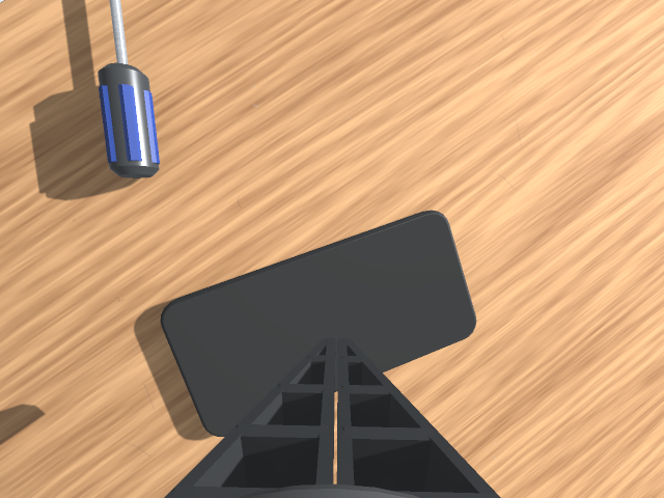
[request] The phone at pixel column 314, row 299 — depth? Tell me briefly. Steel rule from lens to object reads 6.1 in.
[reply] I'll go with the given 6.1 in.
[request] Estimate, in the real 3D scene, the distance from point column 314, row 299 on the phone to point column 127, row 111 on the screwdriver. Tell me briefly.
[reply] I get 4.2 in.
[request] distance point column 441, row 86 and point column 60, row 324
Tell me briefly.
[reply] Straight line: 8.2 in.
